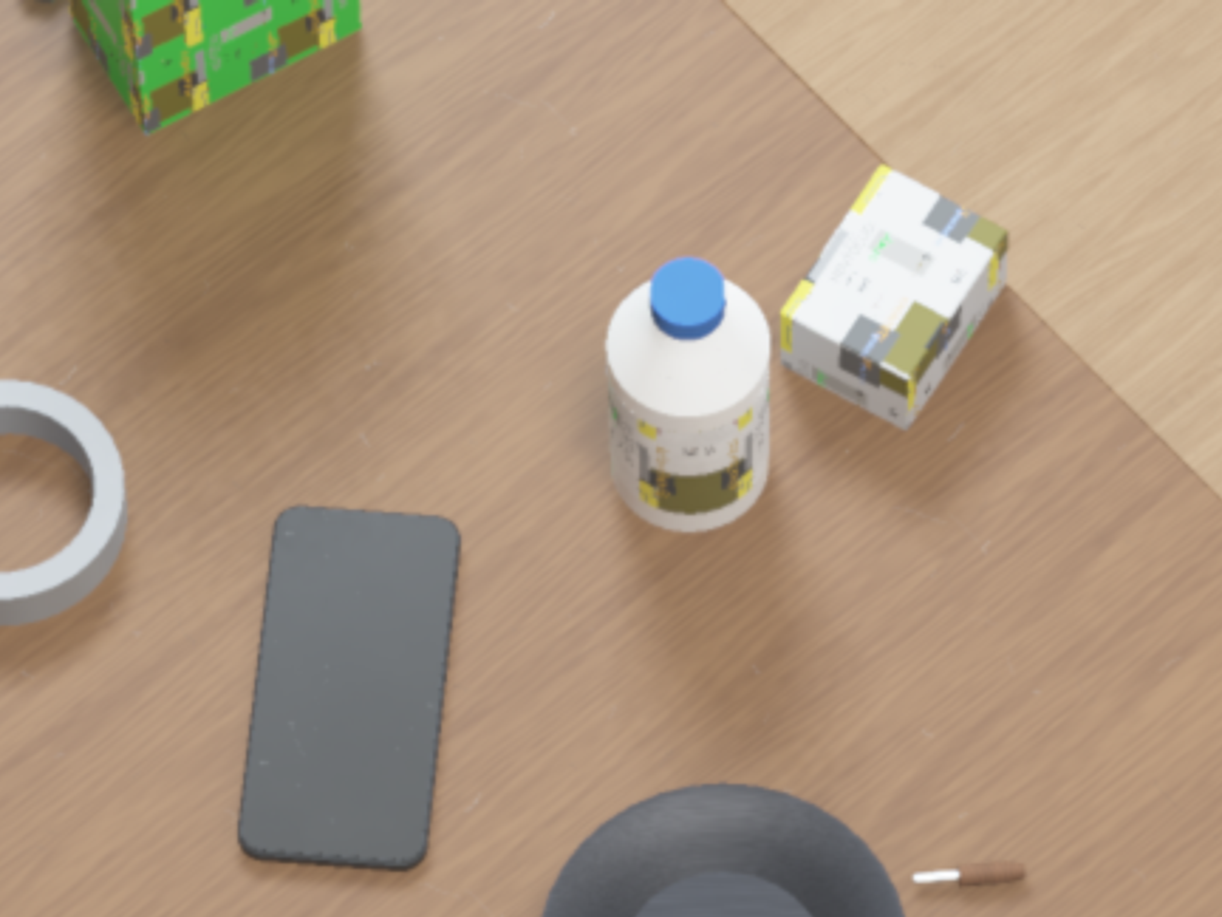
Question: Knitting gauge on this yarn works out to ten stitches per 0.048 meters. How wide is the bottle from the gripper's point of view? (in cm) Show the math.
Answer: Depth: about 376.9 cm
Endpoints: (609, 394), (767, 394)
Size in the image = 767 - 609 = 158 px
Focal length: about 9570 px
Physical size = depth * size in the image / focal length = 376.9 * 158 / 9570 = 6.2 cm
